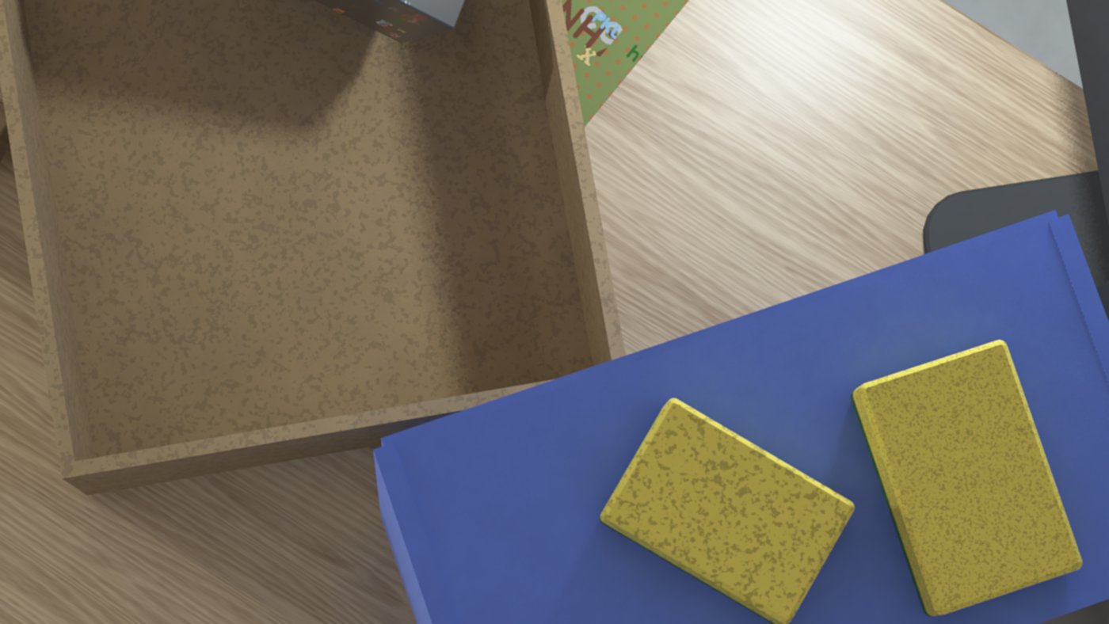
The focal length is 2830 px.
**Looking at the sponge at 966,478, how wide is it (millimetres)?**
66 mm

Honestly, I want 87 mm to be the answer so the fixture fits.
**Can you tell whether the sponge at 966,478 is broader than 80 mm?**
nope

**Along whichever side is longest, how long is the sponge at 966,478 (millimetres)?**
97 mm

